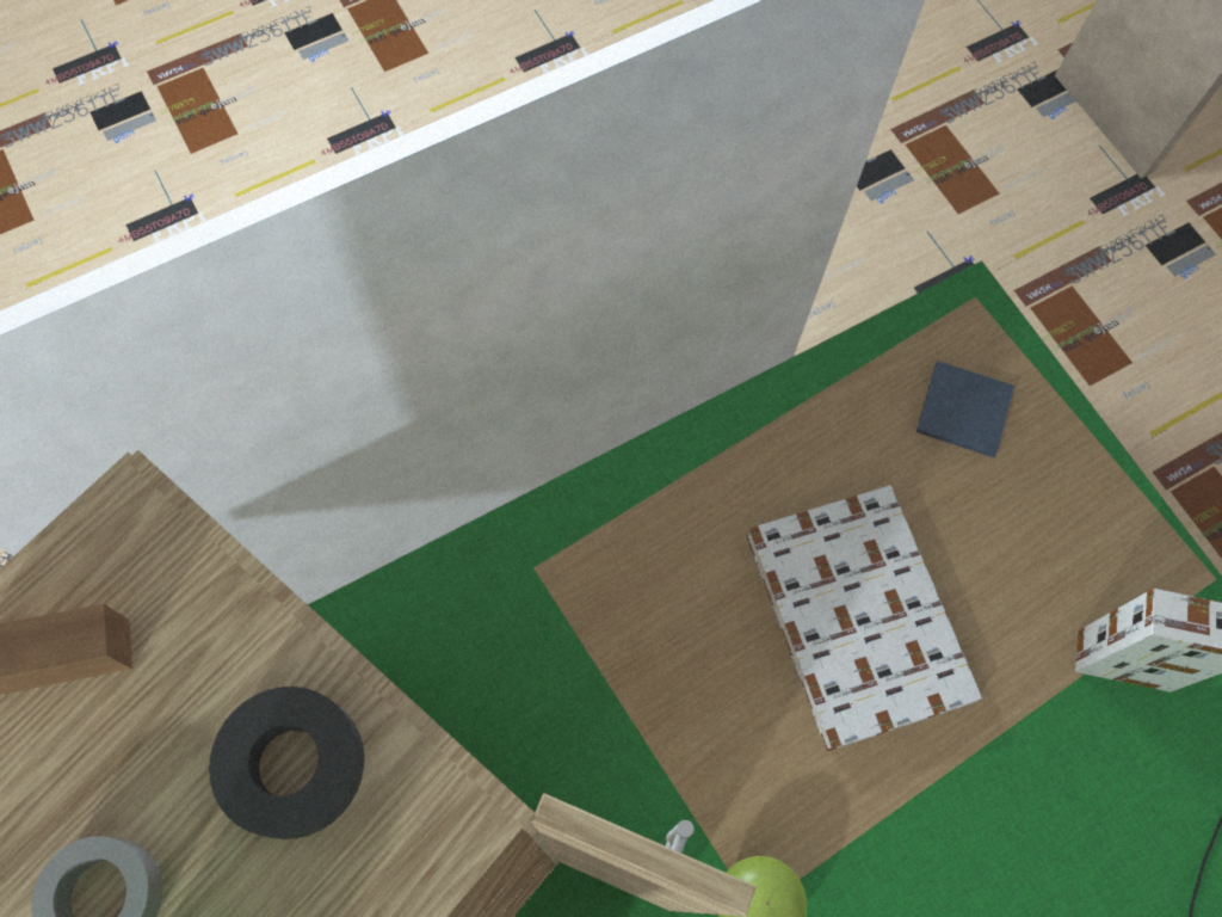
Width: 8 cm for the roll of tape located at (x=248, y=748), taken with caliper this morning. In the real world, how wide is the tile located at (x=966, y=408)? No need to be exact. around 10 cm
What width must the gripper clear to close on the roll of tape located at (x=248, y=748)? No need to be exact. 8 cm
